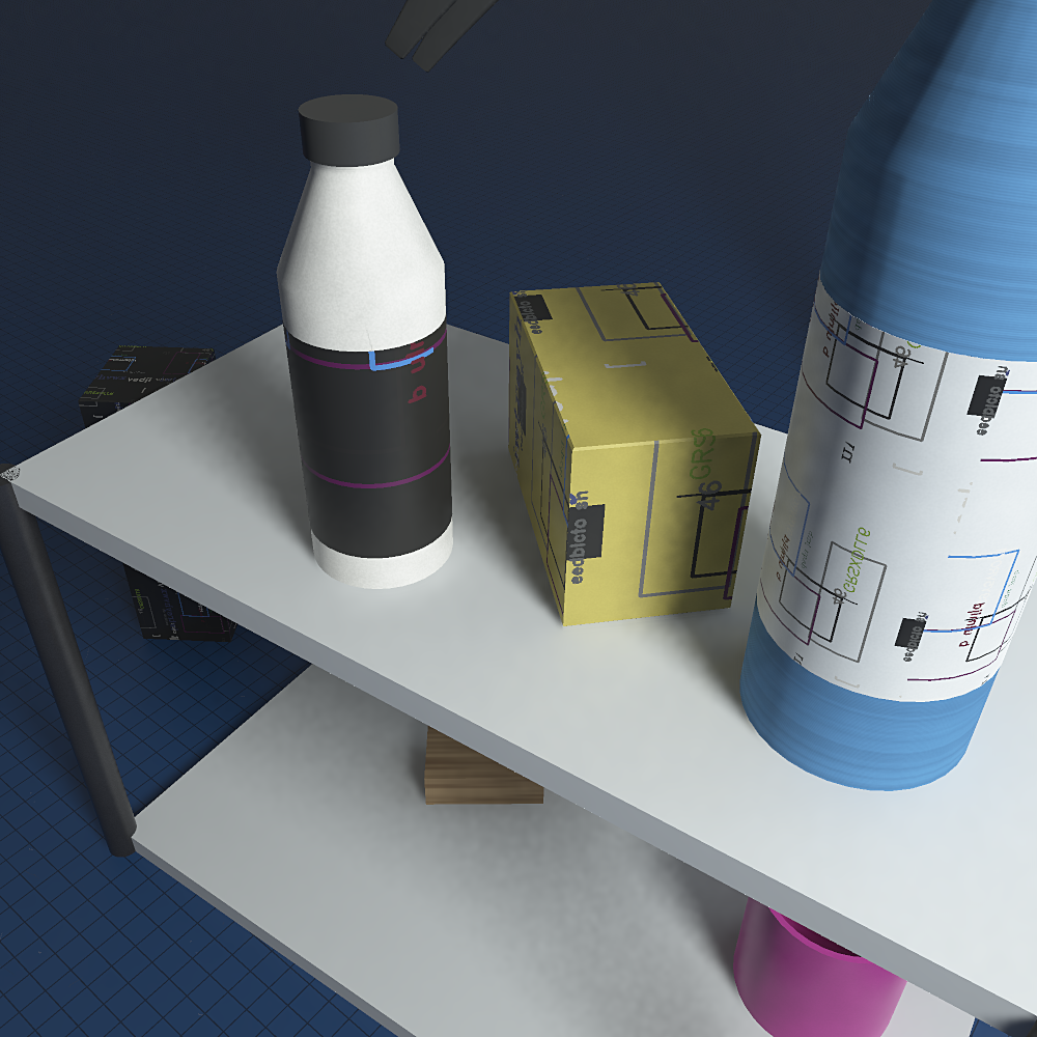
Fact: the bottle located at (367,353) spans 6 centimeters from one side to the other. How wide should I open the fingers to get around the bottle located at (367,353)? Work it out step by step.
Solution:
Physical size ~ 6.0 cm (given)
Answer: 6.0 cm
